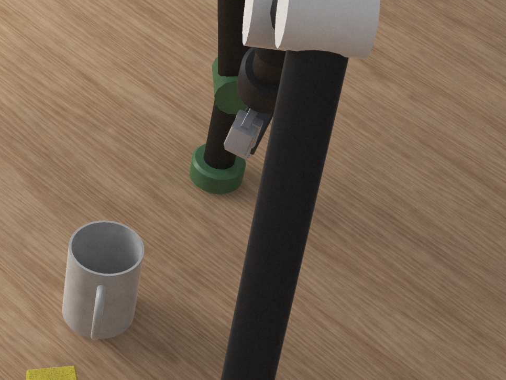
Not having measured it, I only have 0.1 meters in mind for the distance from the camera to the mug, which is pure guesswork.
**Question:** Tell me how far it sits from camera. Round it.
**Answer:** 1.4 meters

